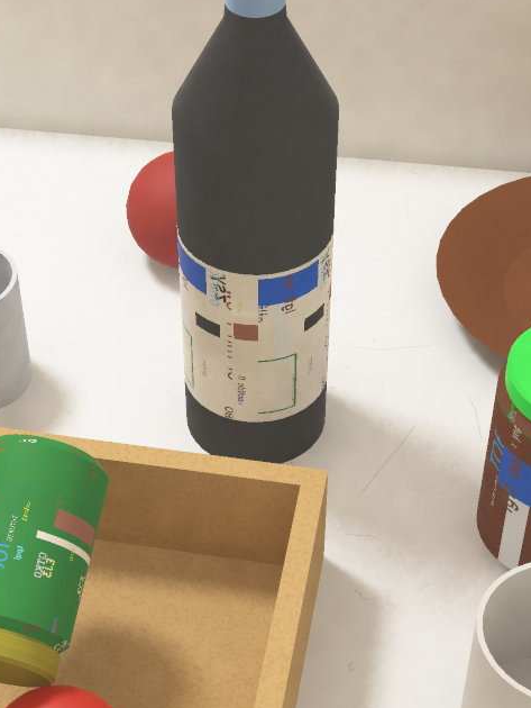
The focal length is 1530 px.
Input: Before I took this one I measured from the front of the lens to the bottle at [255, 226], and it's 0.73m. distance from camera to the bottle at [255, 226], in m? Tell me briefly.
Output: Using the given value, 0.73m.
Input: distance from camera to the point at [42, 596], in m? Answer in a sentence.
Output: It's 0.66m away.
